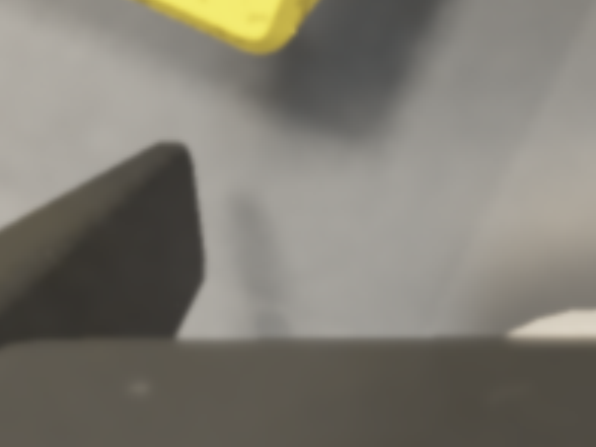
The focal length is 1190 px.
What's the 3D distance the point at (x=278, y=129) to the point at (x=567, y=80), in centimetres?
3.6 cm
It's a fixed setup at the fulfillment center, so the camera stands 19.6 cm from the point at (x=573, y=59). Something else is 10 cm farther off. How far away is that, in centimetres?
29.6 cm
